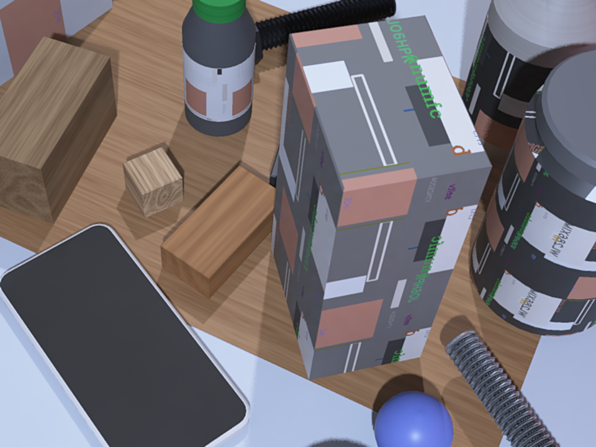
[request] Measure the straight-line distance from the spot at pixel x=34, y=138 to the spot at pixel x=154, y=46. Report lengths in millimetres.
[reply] 144 millimeters
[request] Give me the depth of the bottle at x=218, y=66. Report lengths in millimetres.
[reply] 583 millimeters
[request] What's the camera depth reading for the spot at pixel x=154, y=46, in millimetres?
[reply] 675 millimeters
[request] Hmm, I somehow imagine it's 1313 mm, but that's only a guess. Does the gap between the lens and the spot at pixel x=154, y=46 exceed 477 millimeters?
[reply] yep
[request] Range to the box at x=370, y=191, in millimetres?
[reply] 408 millimeters
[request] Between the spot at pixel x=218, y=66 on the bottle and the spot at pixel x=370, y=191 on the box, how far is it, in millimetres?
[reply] 206 millimeters
